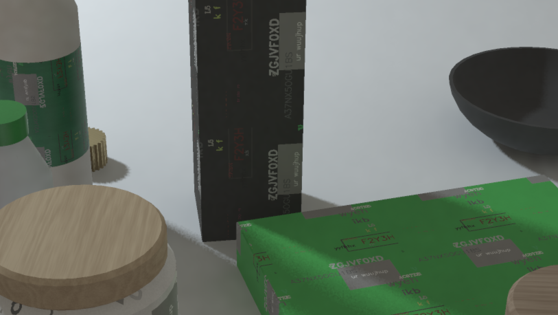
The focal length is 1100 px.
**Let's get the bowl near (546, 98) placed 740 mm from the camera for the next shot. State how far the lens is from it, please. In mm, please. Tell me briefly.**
Along the camera's viewing axis, the bowl near (546, 98) is 901 mm out.

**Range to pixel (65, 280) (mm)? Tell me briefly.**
Pixel (65, 280) is at a depth of 424 mm.

